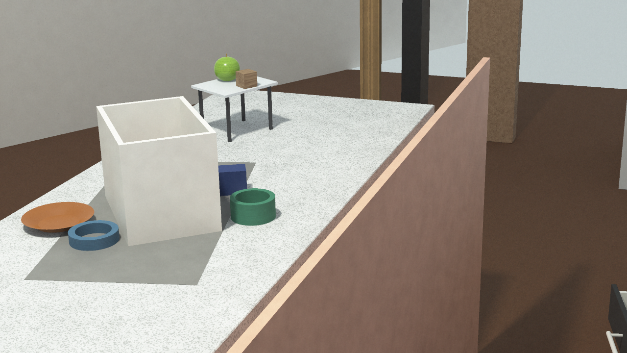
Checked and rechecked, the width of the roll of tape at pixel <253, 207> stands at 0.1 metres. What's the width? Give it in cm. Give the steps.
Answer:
True size = 10.0 cm (from the question)
So the width is 10.0 cm.
